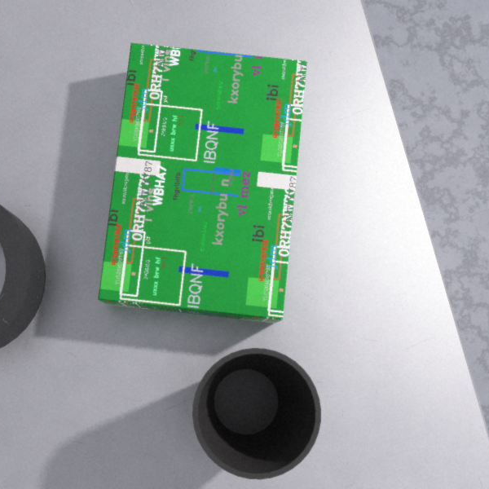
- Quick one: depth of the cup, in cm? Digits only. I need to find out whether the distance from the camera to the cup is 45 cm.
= 51
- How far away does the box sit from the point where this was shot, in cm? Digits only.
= 49
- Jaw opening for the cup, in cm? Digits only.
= 7
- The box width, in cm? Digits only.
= 11
